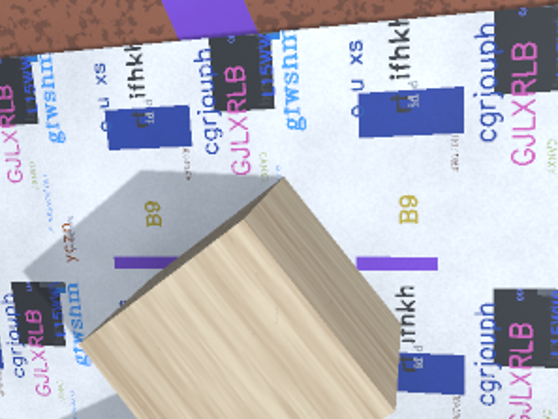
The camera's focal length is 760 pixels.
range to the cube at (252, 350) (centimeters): 15.1
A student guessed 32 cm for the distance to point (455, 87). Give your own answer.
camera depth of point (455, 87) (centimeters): 18
